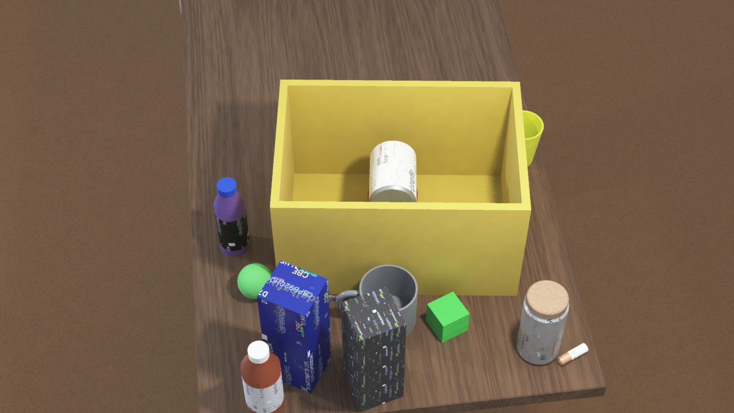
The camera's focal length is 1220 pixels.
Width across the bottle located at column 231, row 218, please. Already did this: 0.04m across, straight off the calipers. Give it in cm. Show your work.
True size ~ 4.0 cm (given)
Answer: 4.0 cm
